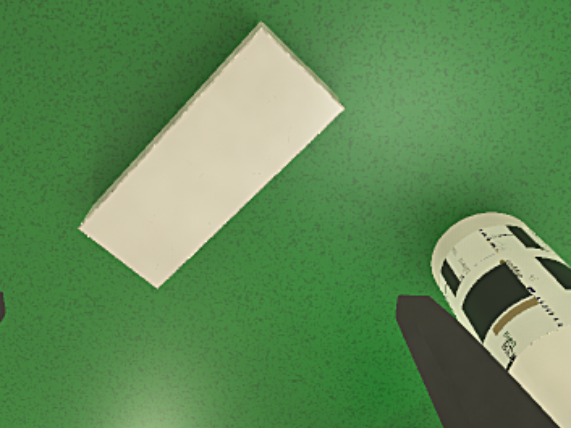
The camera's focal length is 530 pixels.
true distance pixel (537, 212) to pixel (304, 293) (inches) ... 5.2
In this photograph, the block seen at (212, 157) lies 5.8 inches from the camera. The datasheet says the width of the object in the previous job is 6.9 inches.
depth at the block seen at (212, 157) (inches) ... 5.8
